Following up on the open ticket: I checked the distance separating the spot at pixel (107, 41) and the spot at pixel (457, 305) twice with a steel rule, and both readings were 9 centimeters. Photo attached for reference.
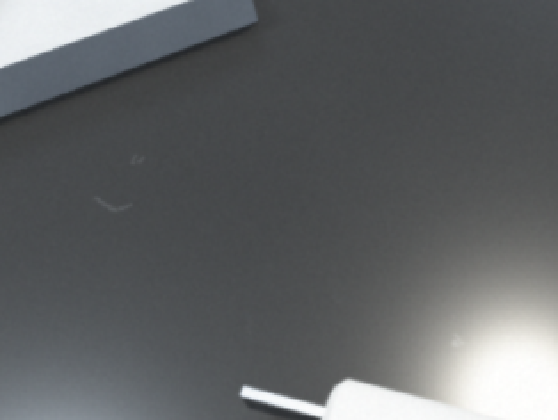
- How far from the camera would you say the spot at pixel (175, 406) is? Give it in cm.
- approximately 11 centimeters
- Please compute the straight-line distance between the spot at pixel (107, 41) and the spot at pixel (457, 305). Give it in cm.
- 9 centimeters
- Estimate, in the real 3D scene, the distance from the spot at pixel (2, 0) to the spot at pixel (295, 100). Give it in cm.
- approximately 8 centimeters
